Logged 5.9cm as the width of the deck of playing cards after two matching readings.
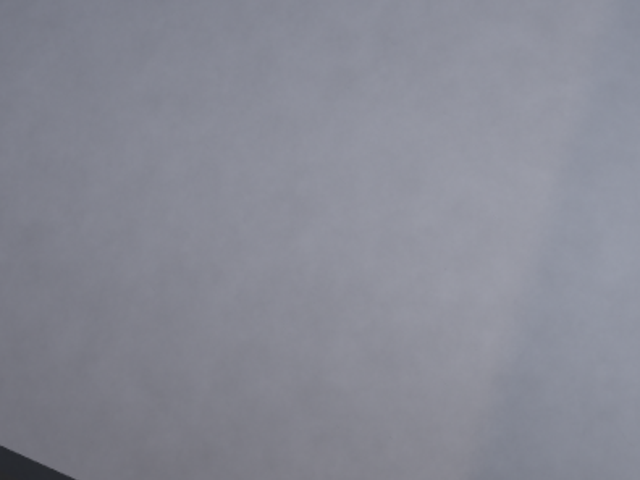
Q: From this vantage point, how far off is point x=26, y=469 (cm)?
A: Approx. 19.4cm.
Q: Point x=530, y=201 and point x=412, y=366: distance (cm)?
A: Approx. 25.5cm.
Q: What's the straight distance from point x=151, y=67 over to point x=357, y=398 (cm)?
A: Approx. 62.5cm.
